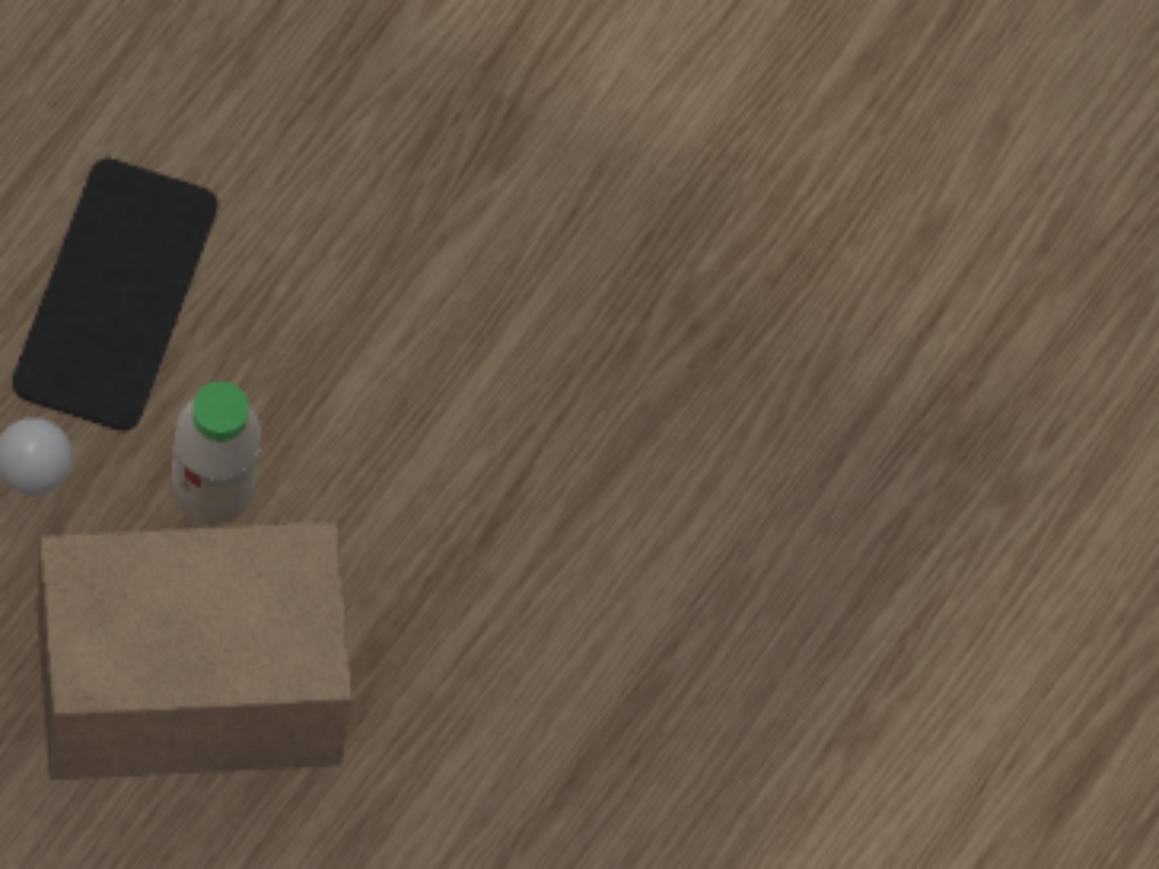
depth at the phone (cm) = 427
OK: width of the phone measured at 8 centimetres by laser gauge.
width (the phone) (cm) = 8
